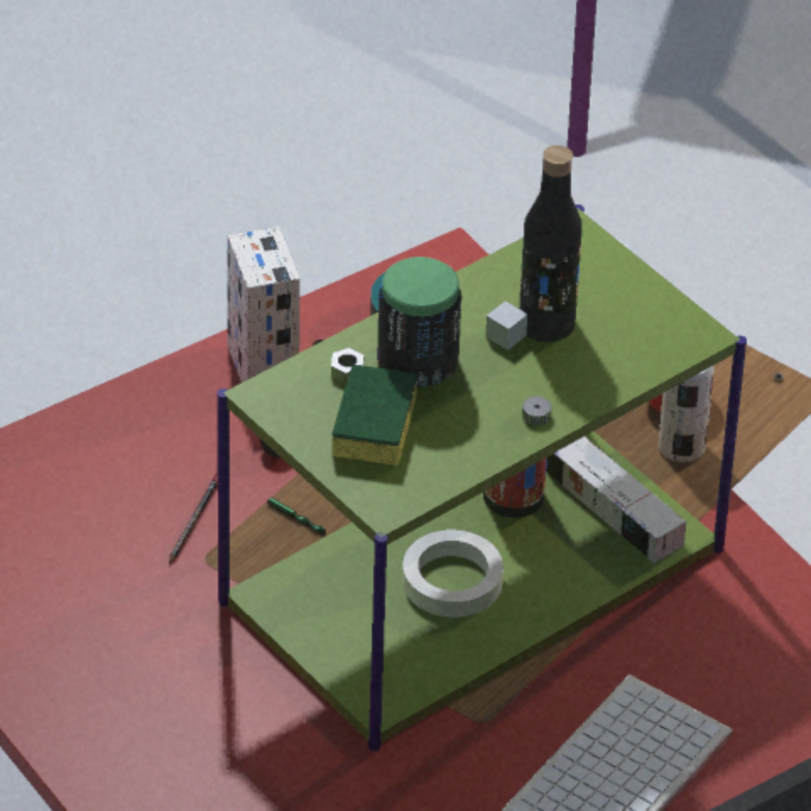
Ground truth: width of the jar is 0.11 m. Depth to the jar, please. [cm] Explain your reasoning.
Physical size ≈ 11.0 cm (given)
Edge pixels: (379, 320), (460, 323)
Size in pixels = √((460 - 379)² + (323 - 320)²) = 81 px
Focal length ≈ 4300 px
Depth = focal length · physical size / size in pixels = 4300 · 11.0 / 81 = 584.0 cm
